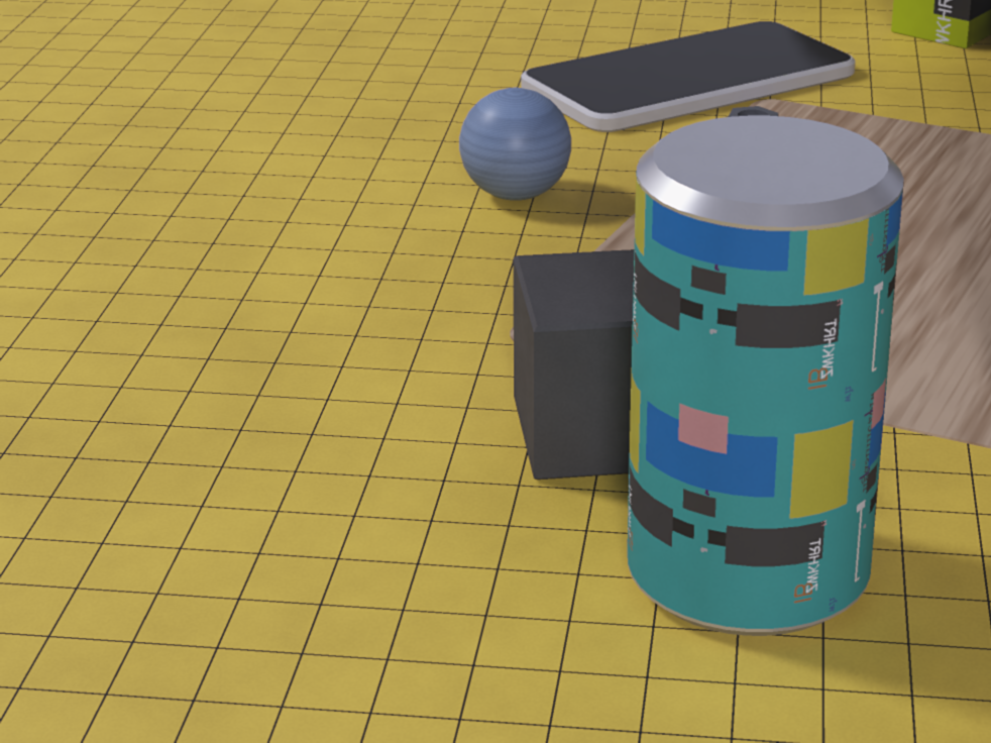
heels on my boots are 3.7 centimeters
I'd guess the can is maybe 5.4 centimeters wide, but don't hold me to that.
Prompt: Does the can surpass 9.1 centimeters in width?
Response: No

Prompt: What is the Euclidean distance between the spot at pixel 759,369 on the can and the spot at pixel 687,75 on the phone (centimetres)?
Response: 41.4

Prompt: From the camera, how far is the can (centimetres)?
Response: 49.8

